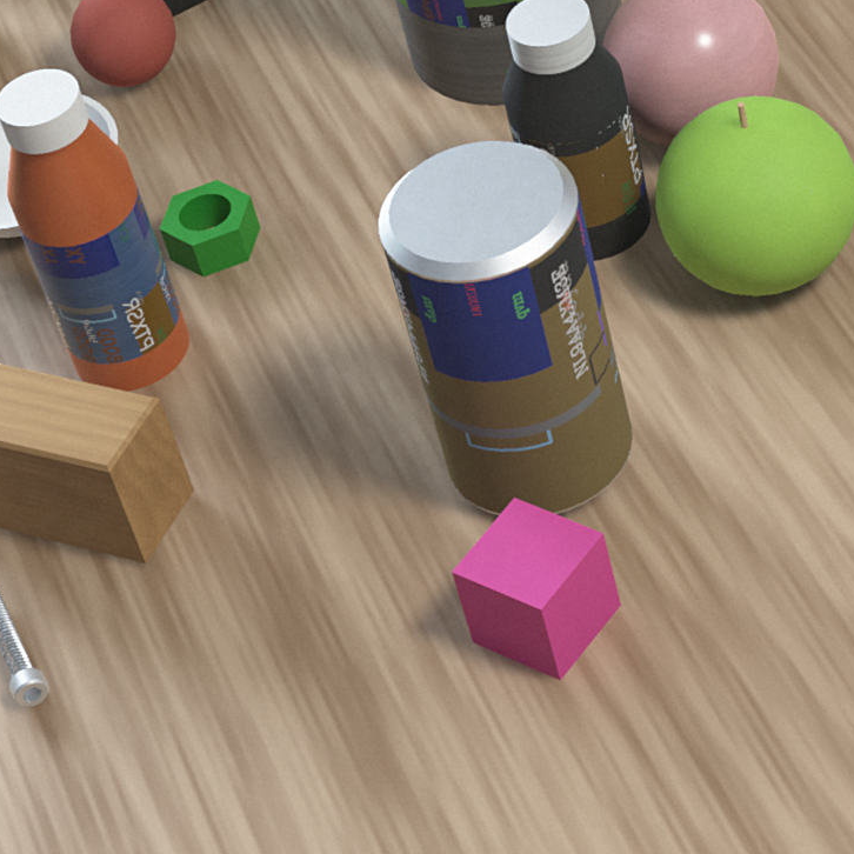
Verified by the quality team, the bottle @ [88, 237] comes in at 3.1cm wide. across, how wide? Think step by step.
Actual span = 3.1 cm (your figure)
There's nothing to calculate: the width is 3.1 cm.
